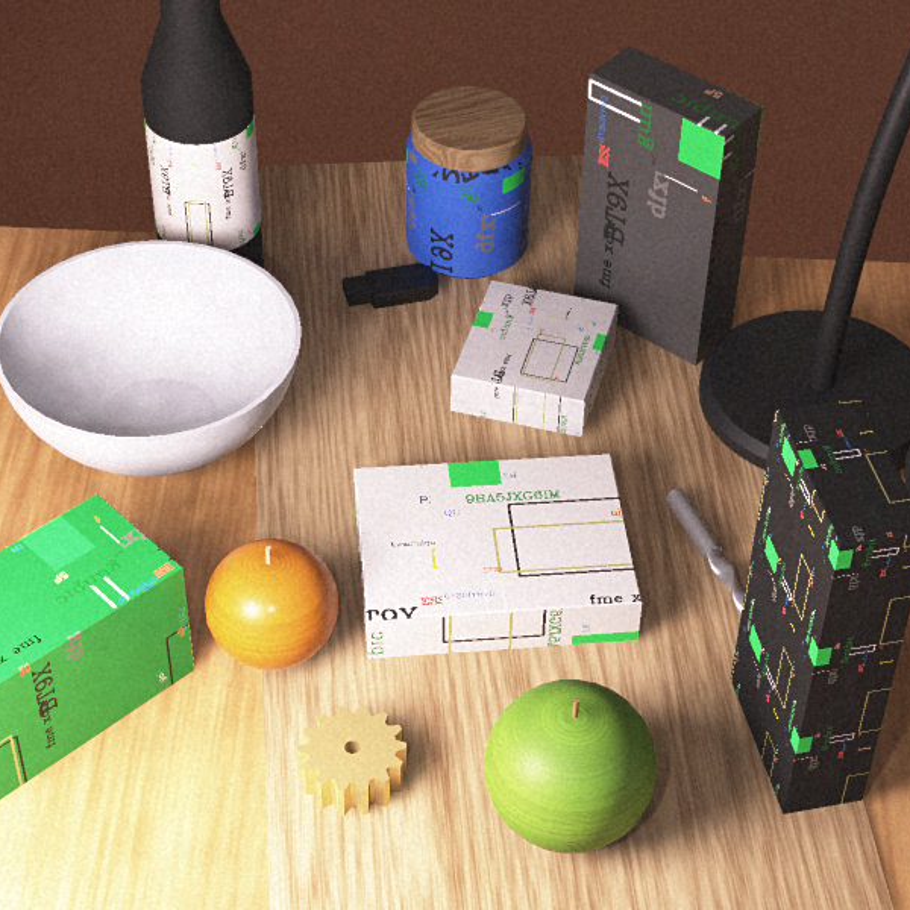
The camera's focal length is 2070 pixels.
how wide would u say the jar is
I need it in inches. Roughly 2.8 in
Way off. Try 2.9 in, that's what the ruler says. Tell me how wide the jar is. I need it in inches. 2.9 in
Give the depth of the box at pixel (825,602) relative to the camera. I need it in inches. Roughly 35.3 in
